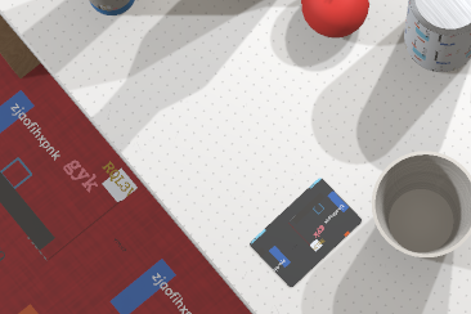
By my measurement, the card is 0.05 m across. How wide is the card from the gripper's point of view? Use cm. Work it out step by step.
True size: about 5.0 cm (as stated)
There's nothing to calculate: the width is 5.0 cm.
